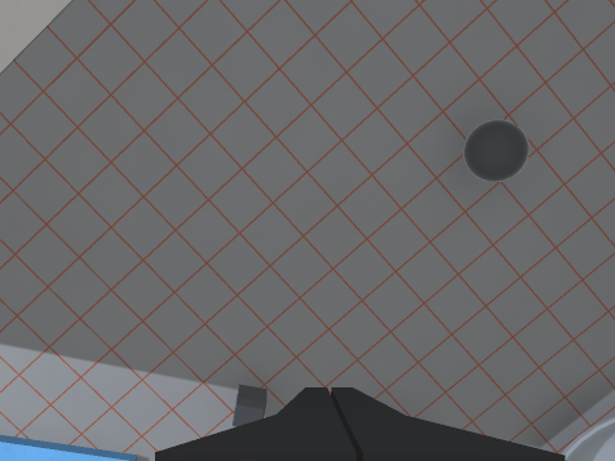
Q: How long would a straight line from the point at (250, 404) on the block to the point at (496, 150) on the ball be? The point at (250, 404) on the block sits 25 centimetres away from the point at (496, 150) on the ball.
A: 25 centimetres
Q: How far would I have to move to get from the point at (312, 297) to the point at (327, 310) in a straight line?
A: 1.6 centimetres
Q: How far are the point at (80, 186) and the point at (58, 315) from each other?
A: 10.1 centimetres
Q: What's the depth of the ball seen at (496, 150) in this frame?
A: 41.2 centimetres
